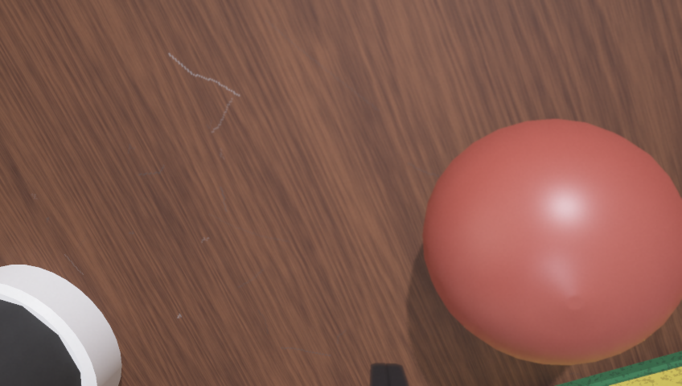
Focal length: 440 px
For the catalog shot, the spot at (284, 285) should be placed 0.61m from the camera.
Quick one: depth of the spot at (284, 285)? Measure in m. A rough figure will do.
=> 0.19
